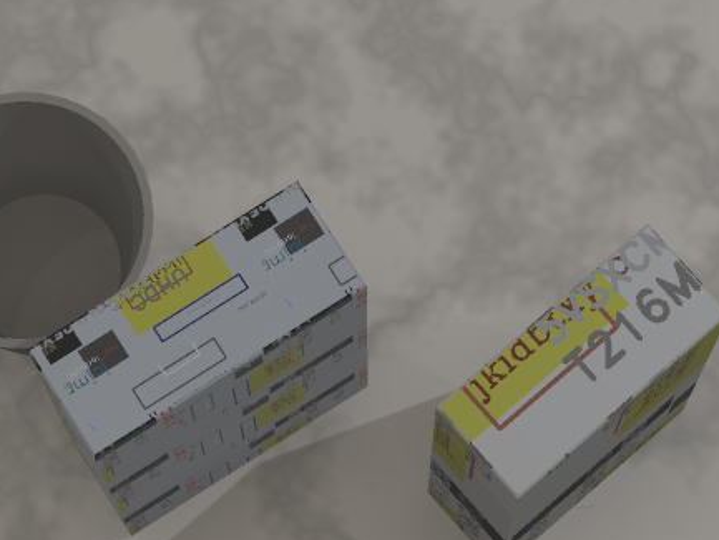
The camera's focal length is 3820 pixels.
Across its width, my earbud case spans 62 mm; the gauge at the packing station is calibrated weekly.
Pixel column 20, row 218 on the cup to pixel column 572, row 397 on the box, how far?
262 mm

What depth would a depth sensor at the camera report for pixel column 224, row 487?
1279 mm

